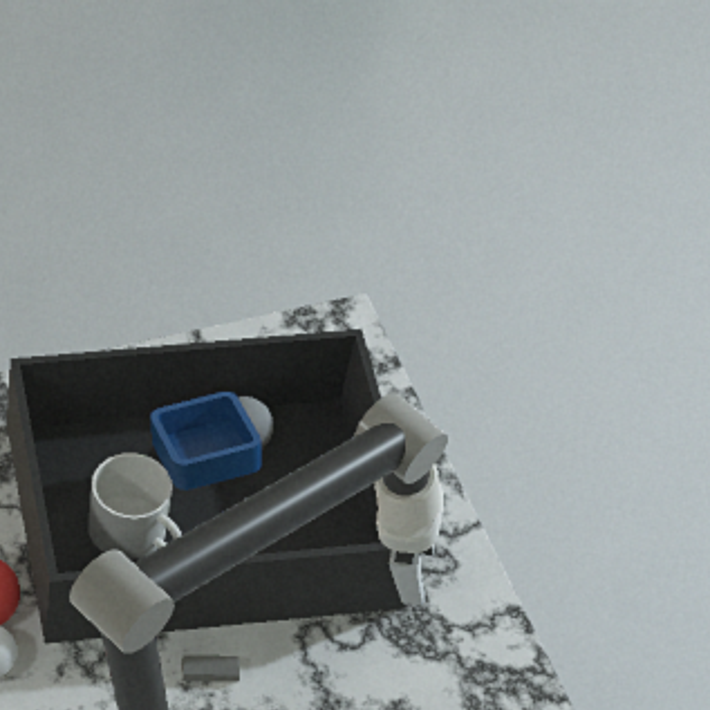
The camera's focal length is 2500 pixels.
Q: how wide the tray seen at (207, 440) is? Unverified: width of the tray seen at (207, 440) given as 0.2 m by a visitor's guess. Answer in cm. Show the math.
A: Distance ≈ 272.2 cm
Endpoints: (158, 453), (253, 428)
Size in the image = √((253 − 158)² + (453 − 428)²) = 98 px
Real size = distance × size in the image ÷ focal length = 272.2 × 98 ÷ 2500 = 10.7 cm
